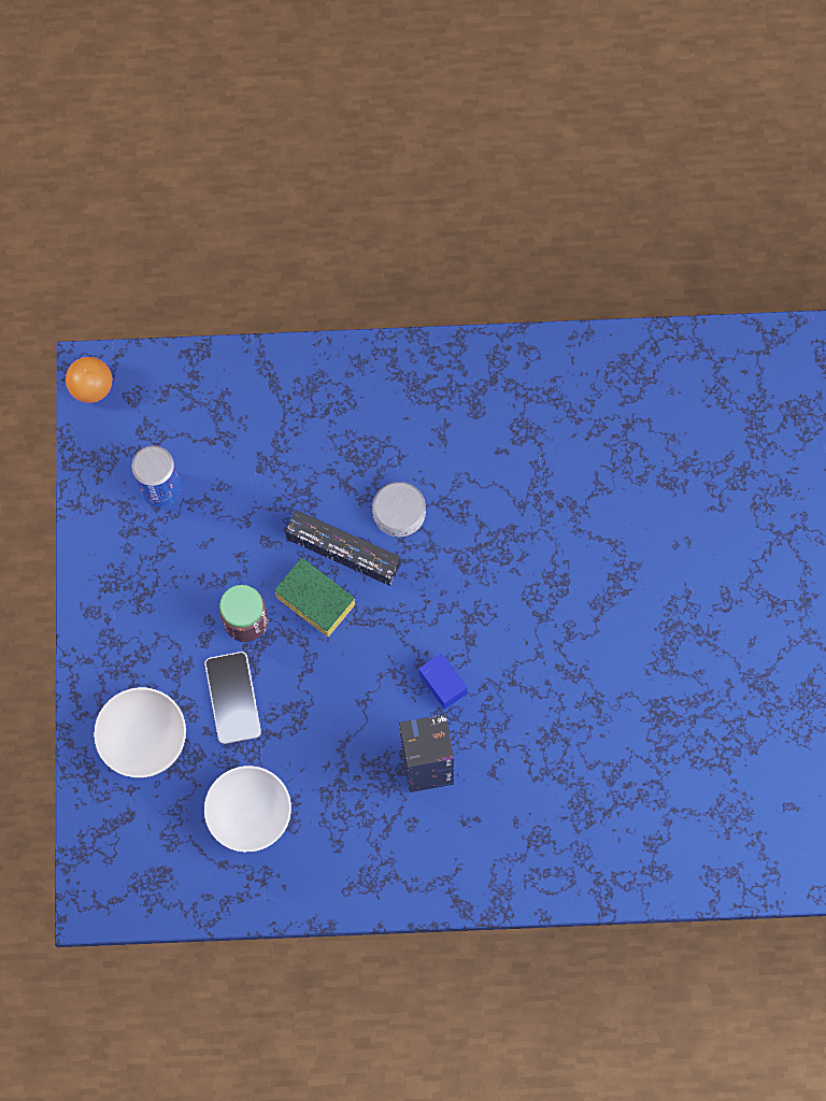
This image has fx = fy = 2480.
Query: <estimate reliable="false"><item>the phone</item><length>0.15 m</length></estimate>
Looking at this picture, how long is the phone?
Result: ~0.14 m
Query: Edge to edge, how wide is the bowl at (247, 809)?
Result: ~0.13 m
